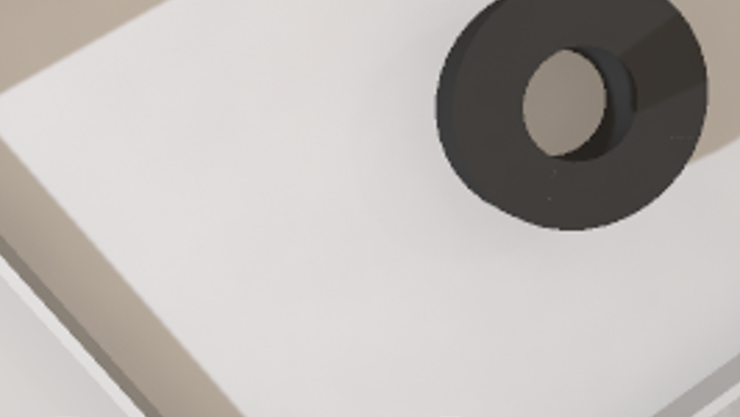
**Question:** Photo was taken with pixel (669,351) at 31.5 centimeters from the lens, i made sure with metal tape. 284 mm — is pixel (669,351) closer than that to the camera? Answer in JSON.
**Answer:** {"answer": false}

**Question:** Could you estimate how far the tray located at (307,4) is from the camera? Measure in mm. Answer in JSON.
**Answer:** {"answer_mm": 269}

